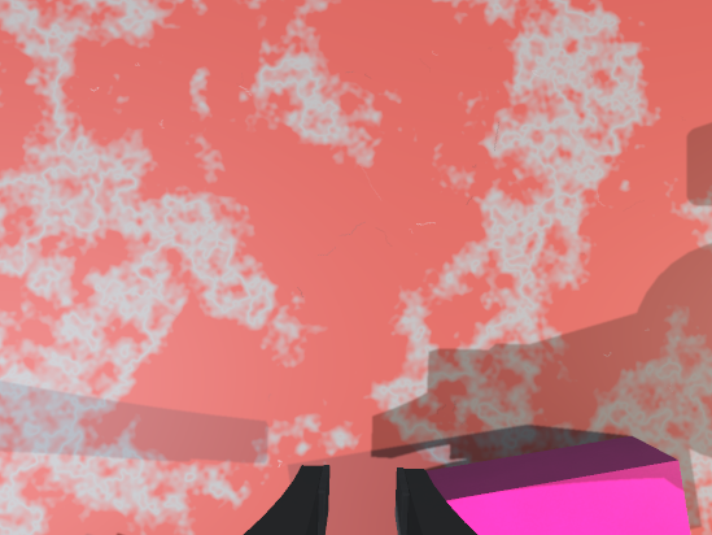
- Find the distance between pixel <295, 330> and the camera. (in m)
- 0.17 m
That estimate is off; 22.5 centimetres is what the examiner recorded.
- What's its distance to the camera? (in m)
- 0.225 m
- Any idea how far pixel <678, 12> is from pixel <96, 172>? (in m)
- 0.288 m
